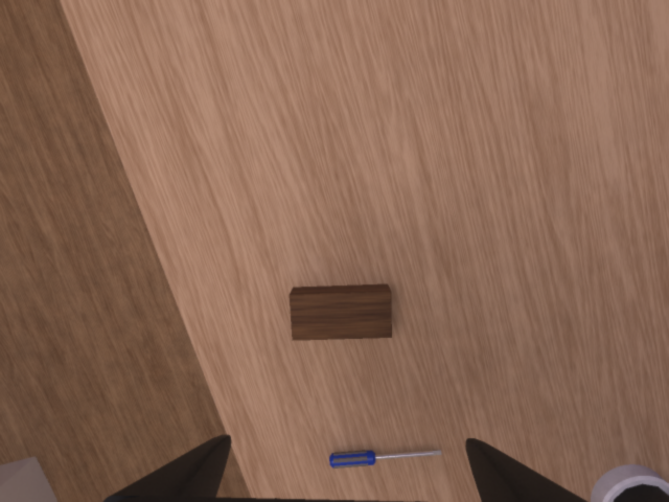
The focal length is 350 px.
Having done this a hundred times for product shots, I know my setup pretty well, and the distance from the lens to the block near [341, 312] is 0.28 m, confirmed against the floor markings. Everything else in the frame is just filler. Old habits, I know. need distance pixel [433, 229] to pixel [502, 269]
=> 0.068 m
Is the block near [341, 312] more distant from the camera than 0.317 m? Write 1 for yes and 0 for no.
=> 0
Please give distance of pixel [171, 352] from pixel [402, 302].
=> 0.889 m
